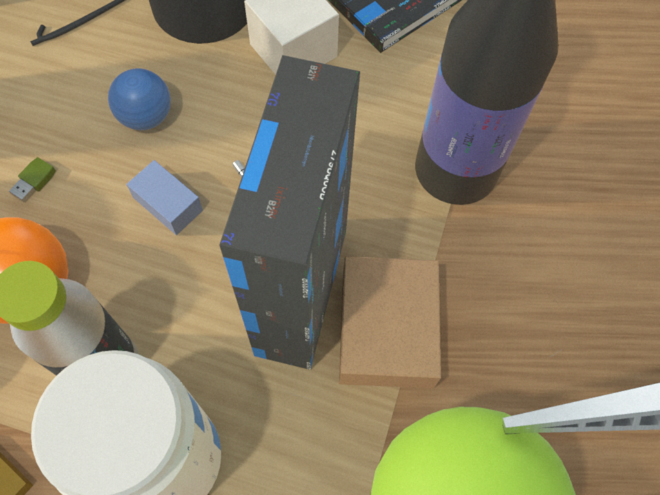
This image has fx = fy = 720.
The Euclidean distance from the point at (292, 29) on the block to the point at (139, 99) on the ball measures 11.6 cm.
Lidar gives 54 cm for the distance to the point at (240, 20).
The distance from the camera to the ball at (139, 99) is 47.7 cm.
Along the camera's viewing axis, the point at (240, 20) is 54 cm out.
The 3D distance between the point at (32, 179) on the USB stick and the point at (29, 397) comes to 14.8 cm.
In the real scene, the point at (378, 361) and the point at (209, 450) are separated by 10.9 cm, point to point.
